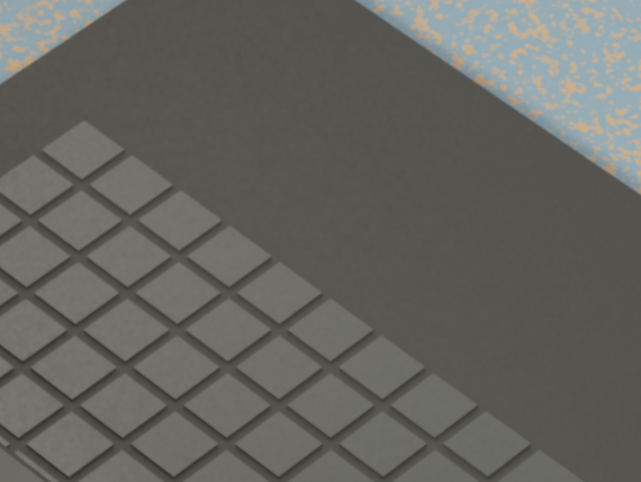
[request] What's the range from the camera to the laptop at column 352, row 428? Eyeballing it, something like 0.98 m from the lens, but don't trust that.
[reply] about 1.33 m
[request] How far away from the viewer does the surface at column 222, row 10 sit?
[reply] about 1.43 m
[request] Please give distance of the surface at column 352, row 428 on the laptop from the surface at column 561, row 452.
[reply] about 0.05 m
